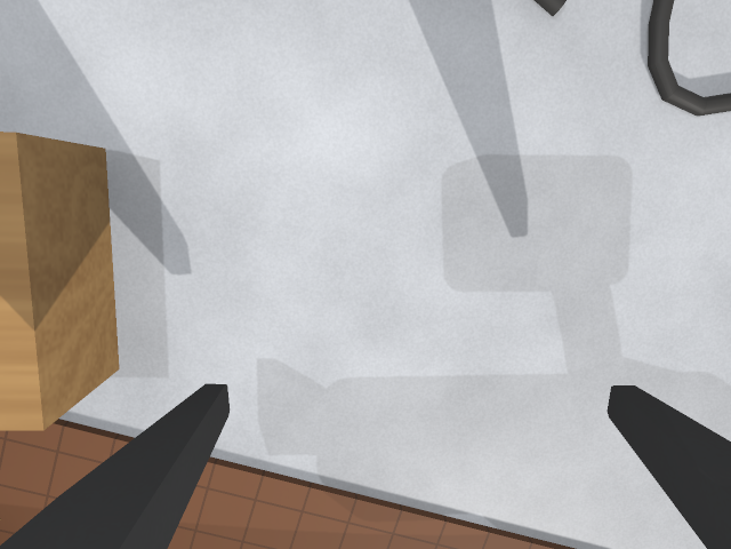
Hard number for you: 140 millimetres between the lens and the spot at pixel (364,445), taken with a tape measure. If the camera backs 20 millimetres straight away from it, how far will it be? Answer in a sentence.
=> Going by the figure you gave, it's 160 millimetres.
